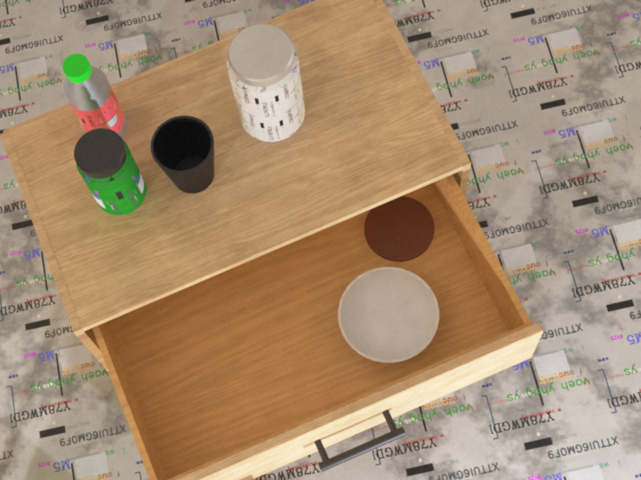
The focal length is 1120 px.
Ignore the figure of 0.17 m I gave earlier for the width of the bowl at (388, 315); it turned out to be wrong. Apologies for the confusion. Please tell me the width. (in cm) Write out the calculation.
Distance from the camera ~ 136.9 cm
Edges: (344, 337), (432, 292)
Size in the image = sqrt((432 - 344)**2 + (337 - 292)**2) = 99 px
Actual size = distance from the camera * size in the image / focal length = 136.9 * 99 / 1120 = 12.1 cm
